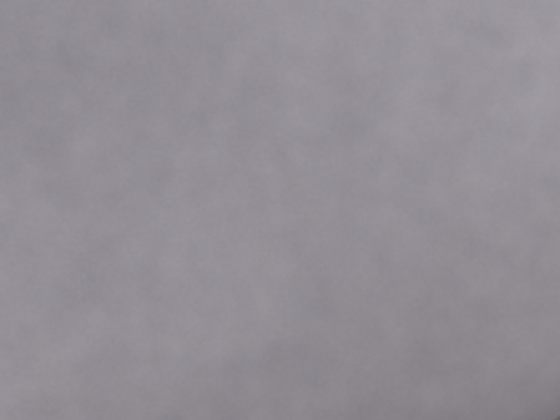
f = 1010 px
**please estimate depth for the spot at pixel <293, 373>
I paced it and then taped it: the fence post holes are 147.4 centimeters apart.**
Around 26.9 centimeters.

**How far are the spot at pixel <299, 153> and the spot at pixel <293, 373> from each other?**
Around 6.6 centimeters.

